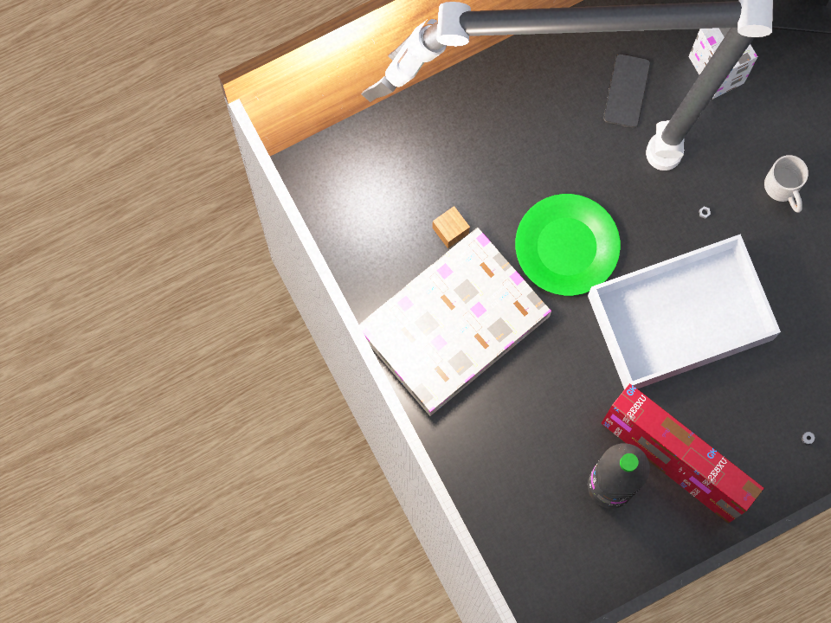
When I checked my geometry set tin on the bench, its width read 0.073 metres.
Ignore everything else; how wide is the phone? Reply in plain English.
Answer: I'd estimate 0.07 metres.
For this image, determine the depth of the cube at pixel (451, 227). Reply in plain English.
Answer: Depth: 3.64 metres.
